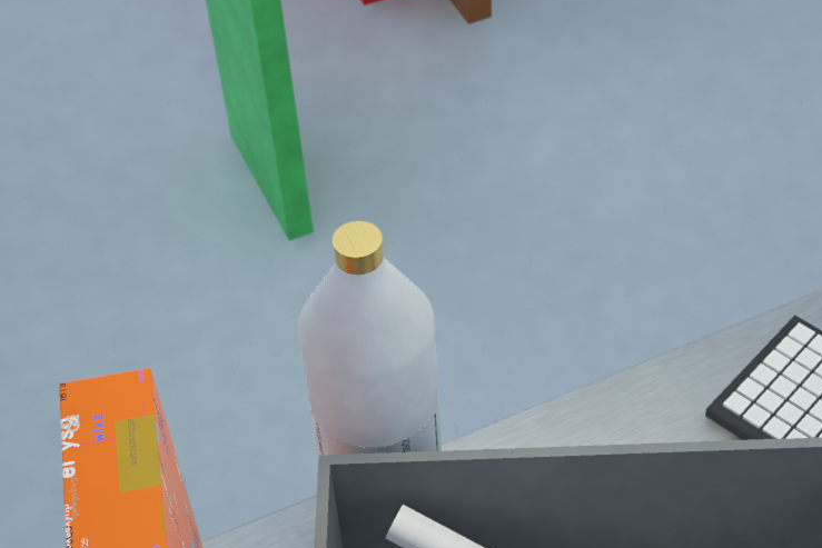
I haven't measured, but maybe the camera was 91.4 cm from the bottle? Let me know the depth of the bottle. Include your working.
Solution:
True span ≈ 8.5 cm
Edges: (300, 341), (434, 334)
Apparent span = √((434 − 300)² + (341 − 334)²) = 134 px
Focal length ≈ 1470 px
Distance from the camera = focal length × true span / apparent span = 1470 × 8.5 / 134 = 93.2 cm
